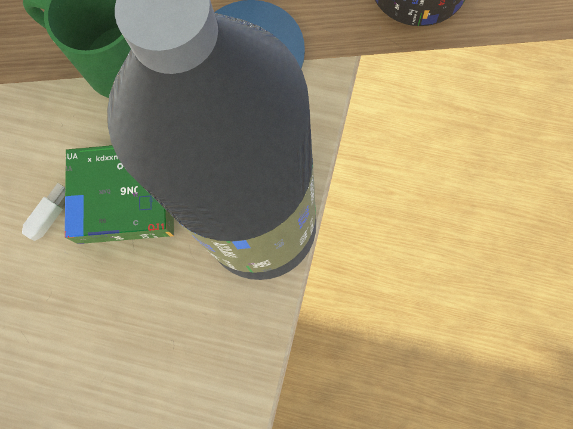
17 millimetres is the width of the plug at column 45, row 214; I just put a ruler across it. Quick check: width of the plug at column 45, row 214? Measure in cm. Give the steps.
True size ~ 1.7 cm (from the question)
There's nothing to calculate: the width is 1.7 cm.
